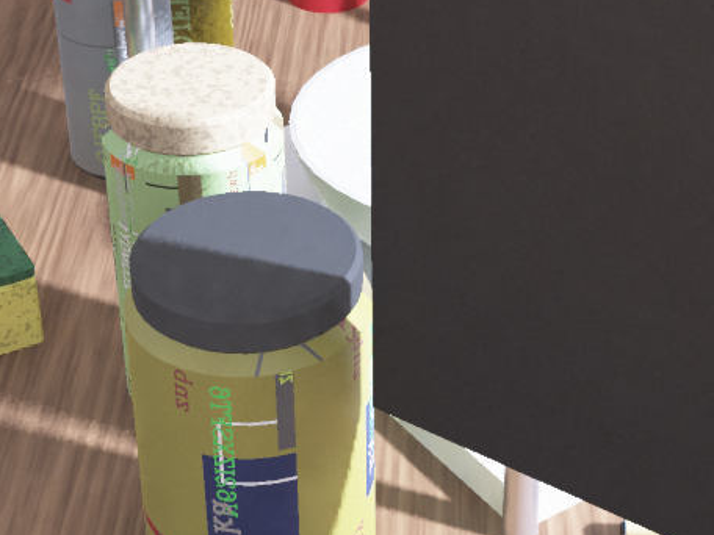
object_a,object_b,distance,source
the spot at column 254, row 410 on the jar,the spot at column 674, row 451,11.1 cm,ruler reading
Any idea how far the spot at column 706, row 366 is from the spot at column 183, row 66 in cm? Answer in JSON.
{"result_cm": 22}
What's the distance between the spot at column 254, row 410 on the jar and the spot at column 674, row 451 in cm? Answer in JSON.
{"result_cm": 11.1}
